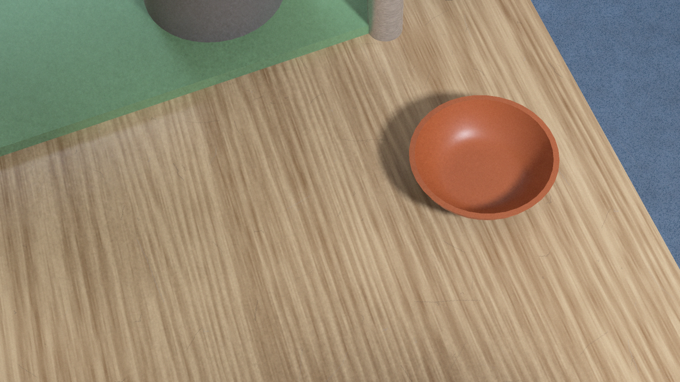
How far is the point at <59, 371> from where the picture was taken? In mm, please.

511 mm

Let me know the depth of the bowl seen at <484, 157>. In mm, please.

566 mm

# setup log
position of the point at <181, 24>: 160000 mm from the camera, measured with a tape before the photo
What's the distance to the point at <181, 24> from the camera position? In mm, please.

About 601 mm, going by the photo. Is 160000 mm a typo?

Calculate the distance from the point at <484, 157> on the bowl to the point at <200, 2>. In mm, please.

178 mm

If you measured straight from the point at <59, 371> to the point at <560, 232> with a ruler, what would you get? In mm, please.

262 mm

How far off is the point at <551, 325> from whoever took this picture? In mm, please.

517 mm

